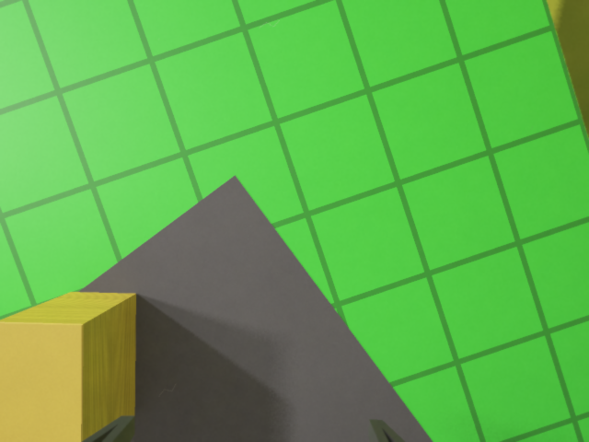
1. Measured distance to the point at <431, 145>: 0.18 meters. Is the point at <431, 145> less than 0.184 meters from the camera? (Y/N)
Y
